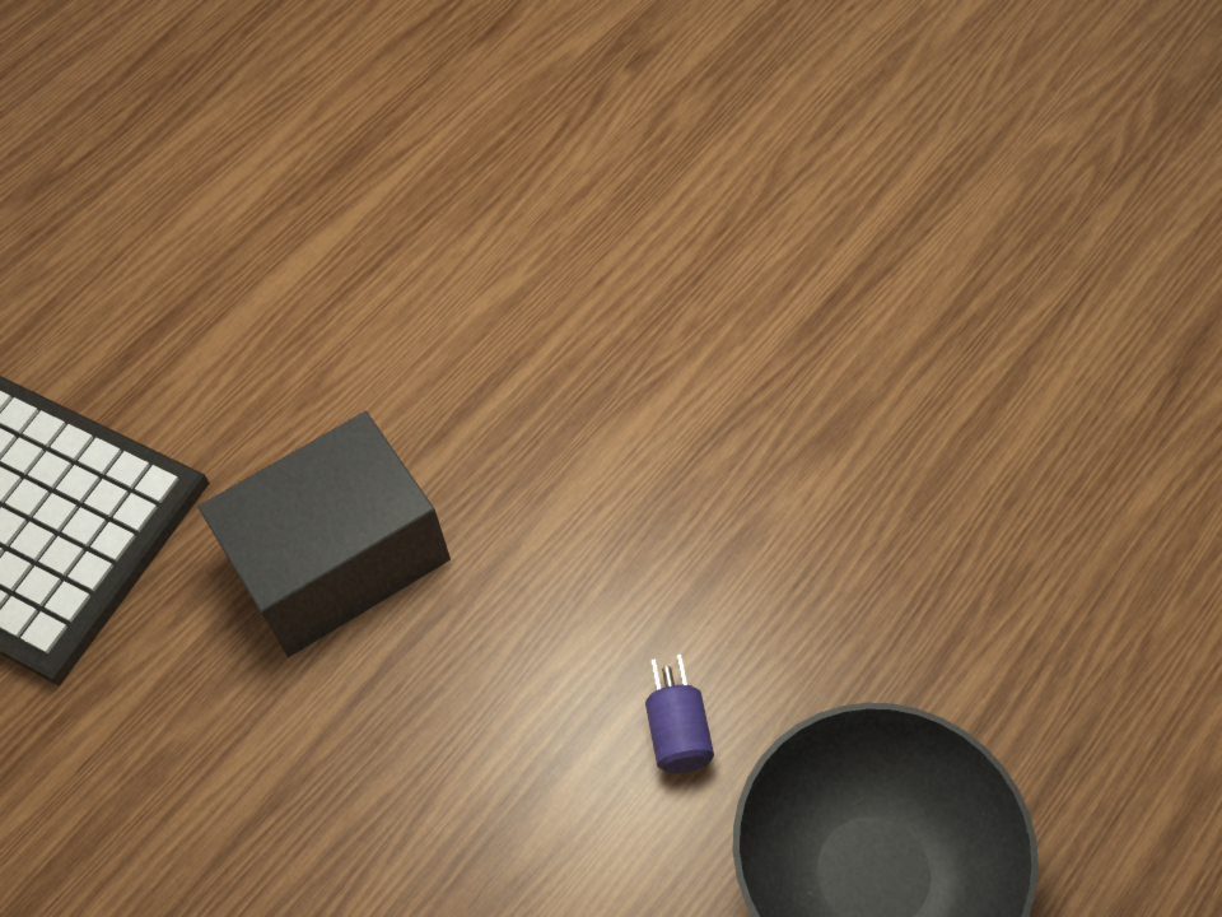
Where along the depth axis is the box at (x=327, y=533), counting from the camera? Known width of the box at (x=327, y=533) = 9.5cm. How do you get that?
Actual size = 9.5 cm (your figure)
Edges: (243, 581), (413, 479)
Apparent size = √((413 − 243)² + (581 − 479)²) = 198 px
Focal length ≈ 1520 px
Distance = focal length × actual size ÷ apparent size = 1520 × 9.5 ÷ 198 = 72.9 cm
